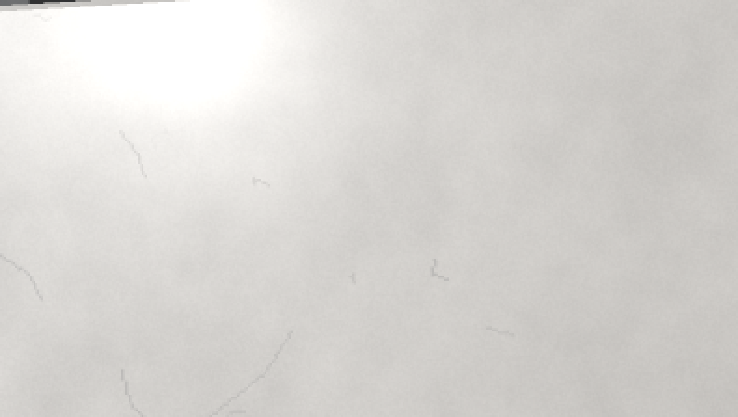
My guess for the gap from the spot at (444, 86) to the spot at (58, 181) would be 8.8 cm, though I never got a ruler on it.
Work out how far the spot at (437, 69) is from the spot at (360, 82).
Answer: 2.1 cm.
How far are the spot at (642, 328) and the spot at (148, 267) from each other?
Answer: 13.4 cm.
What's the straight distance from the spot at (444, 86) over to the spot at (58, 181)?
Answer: 10.7 cm.
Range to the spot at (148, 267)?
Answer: 28.7 cm.
